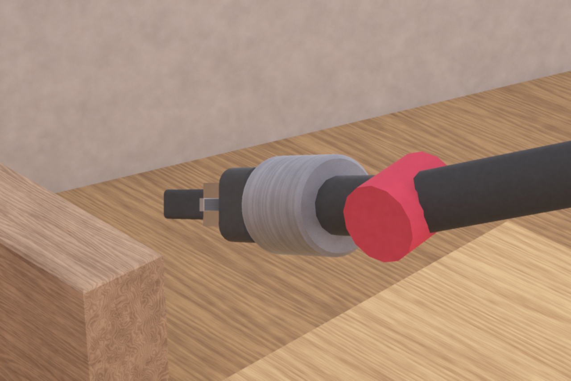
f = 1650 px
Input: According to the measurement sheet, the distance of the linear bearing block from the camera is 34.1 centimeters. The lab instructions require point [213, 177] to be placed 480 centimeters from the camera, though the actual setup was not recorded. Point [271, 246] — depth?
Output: 119.4 centimeters
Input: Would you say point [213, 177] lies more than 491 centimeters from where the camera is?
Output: nope
